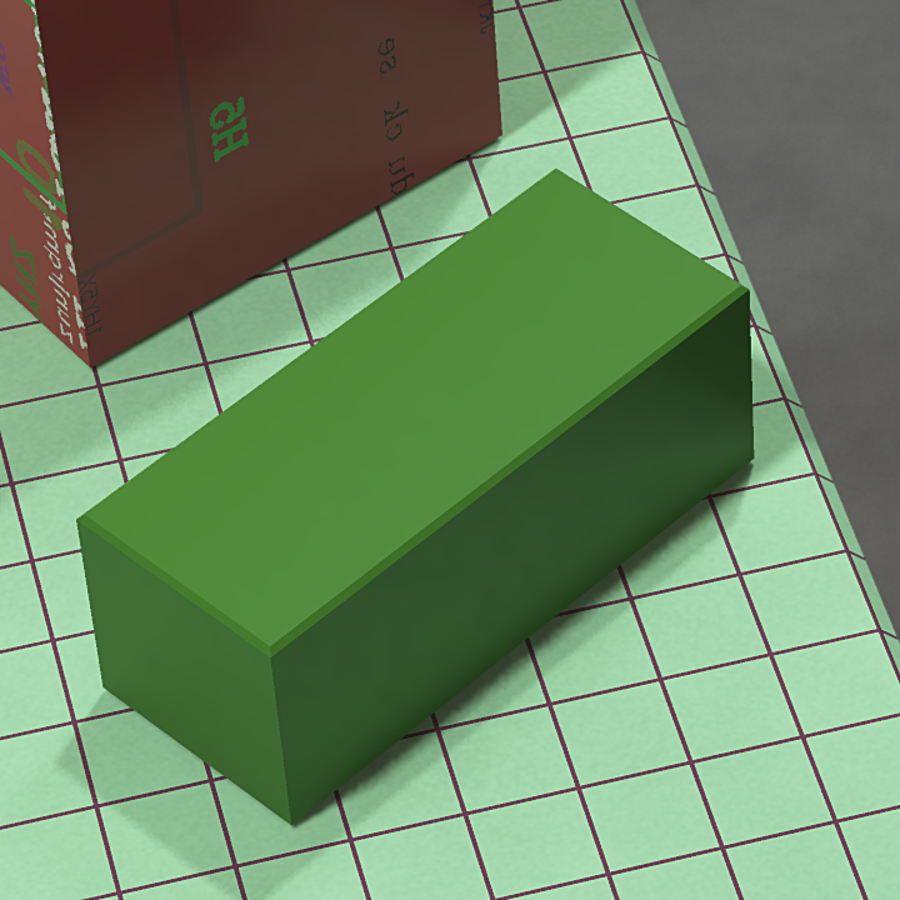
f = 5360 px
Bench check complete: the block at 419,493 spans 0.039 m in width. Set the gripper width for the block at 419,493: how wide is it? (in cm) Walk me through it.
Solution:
Actual size ≈ 3.9 cm (your figure)
So the width is 3.9 cm.
